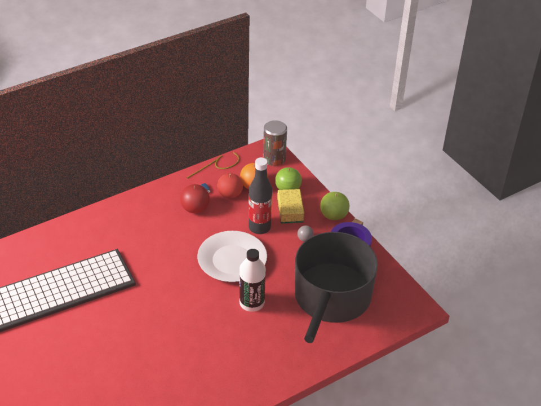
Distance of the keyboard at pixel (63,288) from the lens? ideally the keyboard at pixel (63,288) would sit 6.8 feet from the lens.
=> 7.6 feet
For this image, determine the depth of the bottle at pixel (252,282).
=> 7.3 feet
